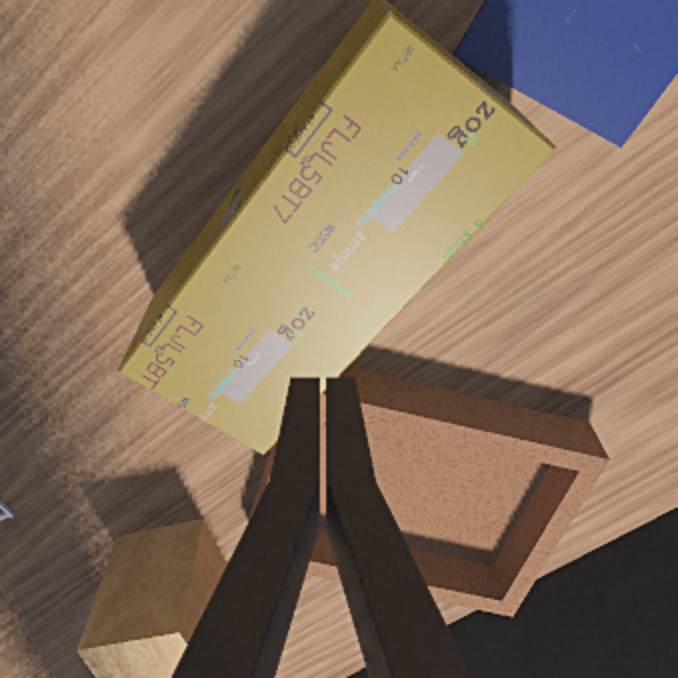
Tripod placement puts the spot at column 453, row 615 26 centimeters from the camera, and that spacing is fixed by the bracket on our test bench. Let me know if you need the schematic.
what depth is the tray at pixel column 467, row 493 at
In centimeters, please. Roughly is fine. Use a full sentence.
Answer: The camera is separated from the tray at pixel column 467, row 493 by 22 centimeters.
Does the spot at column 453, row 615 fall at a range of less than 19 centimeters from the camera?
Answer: No
